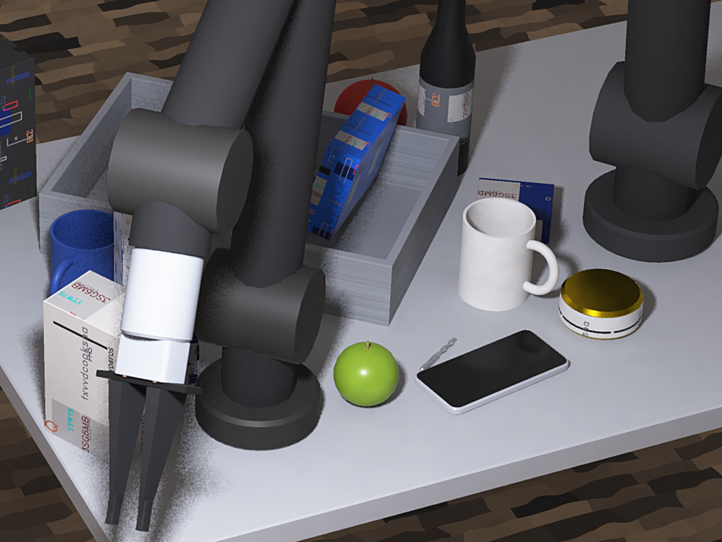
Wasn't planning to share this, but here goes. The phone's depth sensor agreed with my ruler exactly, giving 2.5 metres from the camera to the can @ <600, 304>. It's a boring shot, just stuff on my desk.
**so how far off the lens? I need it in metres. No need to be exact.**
2.5 metres.

